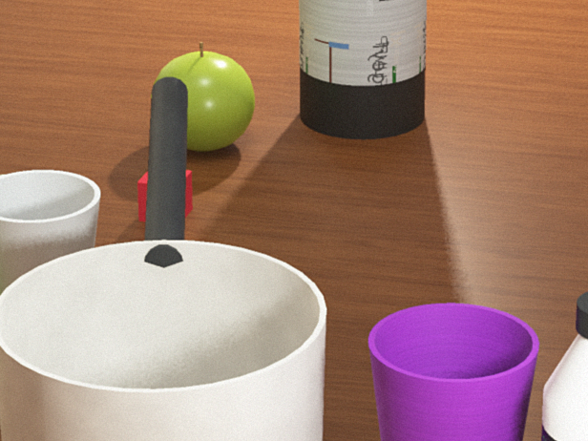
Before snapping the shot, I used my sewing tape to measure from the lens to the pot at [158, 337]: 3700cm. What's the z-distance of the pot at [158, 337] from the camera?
I think there's been a mix-up: it looks like 135cm, not 3700cm.
